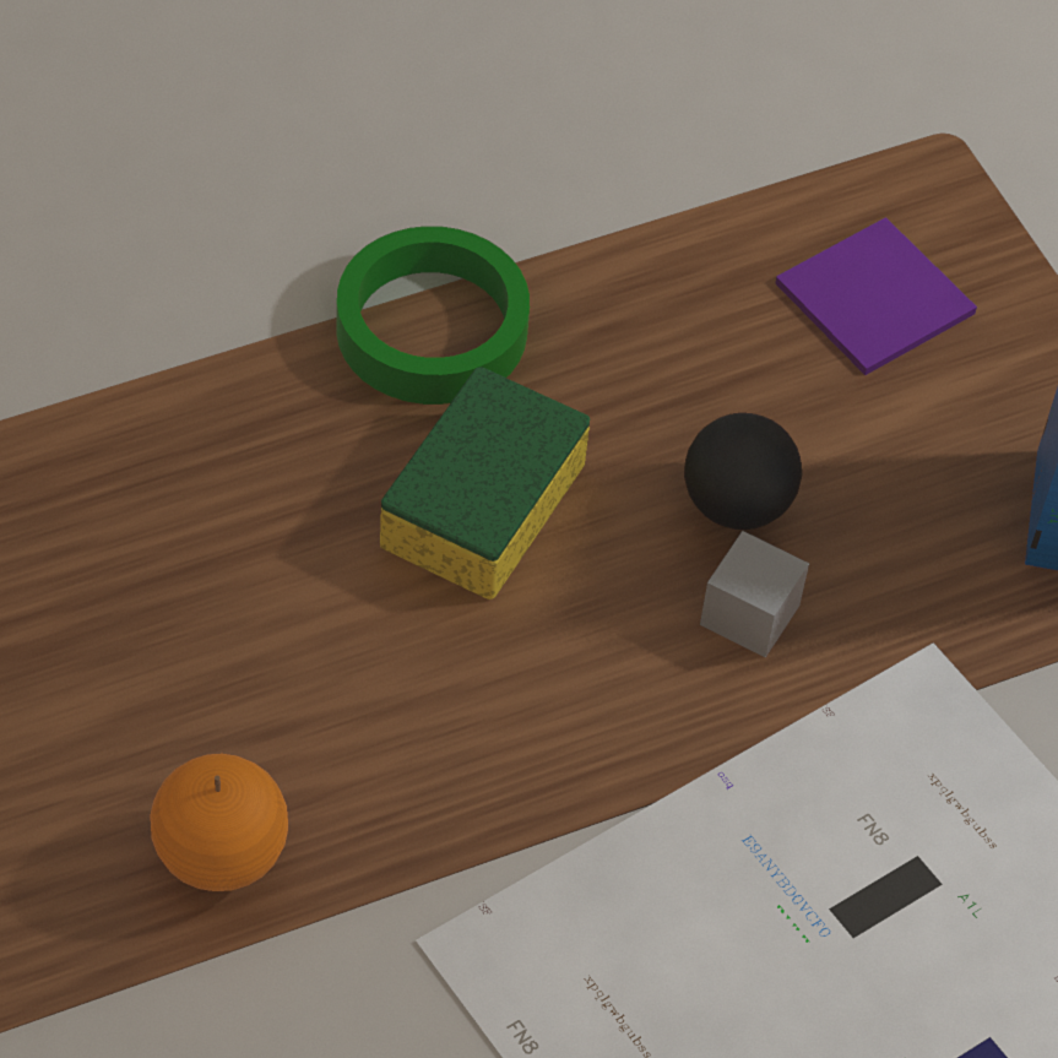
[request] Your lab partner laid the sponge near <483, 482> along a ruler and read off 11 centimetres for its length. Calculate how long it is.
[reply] 11 centimetres.
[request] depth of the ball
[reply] 159 centimetres.
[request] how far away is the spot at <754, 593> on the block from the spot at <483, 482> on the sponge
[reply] 15 centimetres.
